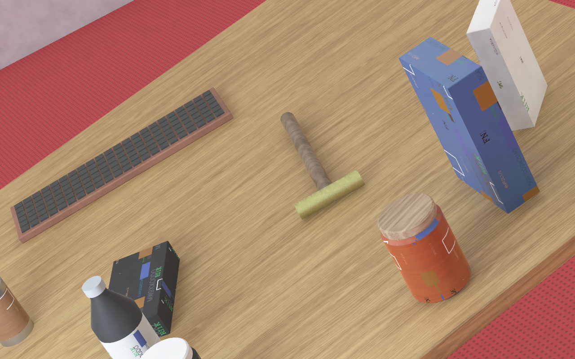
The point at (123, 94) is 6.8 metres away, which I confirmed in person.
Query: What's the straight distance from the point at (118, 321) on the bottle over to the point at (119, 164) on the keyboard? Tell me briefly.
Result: 0.92 metres
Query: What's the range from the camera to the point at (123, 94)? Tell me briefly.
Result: Based on your figure, 6.8 metres.
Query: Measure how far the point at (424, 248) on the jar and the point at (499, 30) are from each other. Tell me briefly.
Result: I get 0.52 metres.
